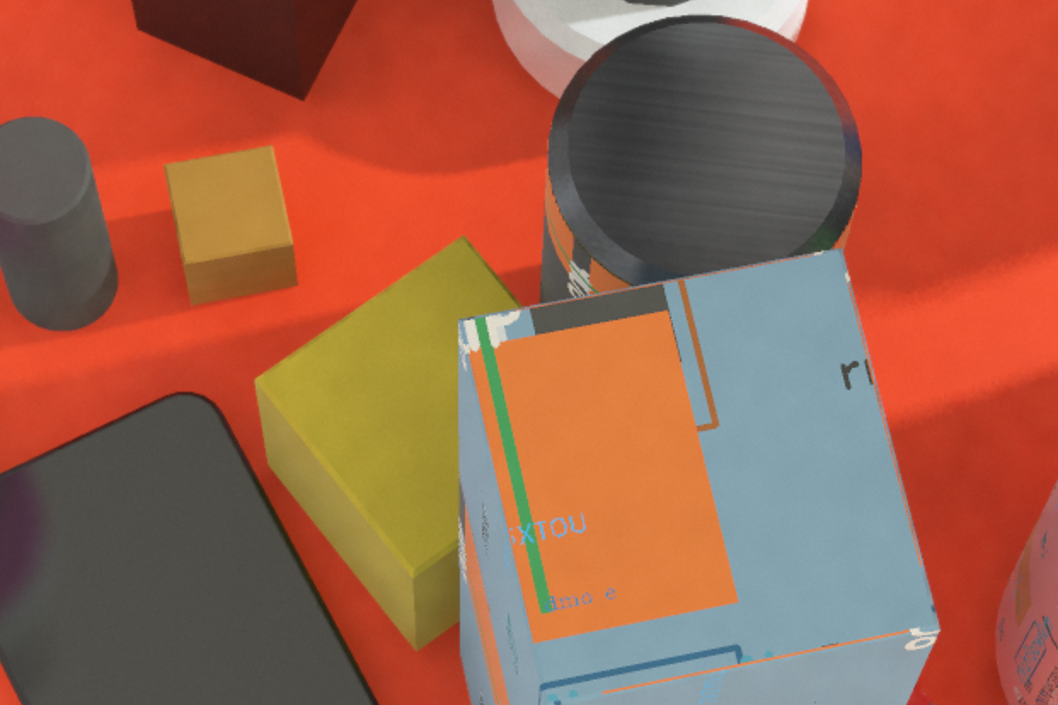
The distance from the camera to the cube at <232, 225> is 0.804 metres.
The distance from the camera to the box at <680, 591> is 0.593 metres.
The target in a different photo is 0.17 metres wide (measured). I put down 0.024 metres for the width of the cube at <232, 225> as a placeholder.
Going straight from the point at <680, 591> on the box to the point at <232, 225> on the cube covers 0.253 metres.
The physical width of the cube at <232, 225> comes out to 0.026 metres.
